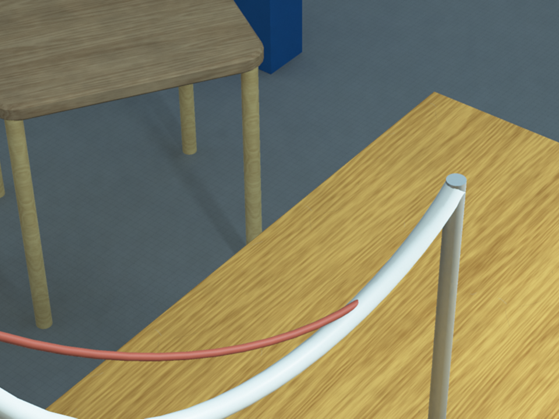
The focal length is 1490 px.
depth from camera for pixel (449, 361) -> approx. 100.4 cm
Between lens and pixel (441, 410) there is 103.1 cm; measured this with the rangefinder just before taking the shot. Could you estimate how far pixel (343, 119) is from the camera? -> approx. 298.3 cm
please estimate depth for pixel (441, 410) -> 103.1 cm
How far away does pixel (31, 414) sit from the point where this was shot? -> approx. 78.5 cm
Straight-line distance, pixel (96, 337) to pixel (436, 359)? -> approx. 155.9 cm
